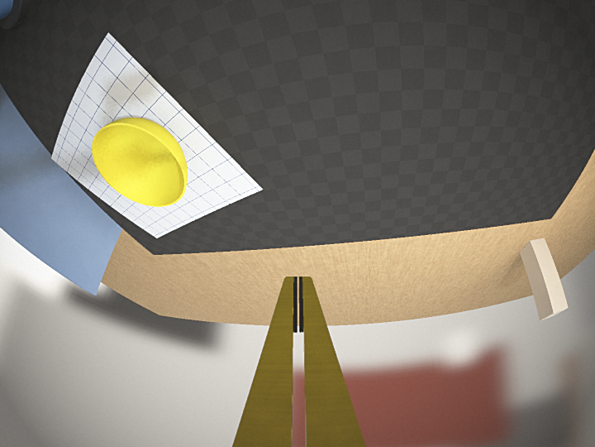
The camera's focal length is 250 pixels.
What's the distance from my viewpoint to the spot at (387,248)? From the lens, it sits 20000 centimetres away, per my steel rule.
20000 centimetres can't be right. It looks like about 197.5 centimetres.
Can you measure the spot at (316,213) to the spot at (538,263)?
approx. 268.4 centimetres
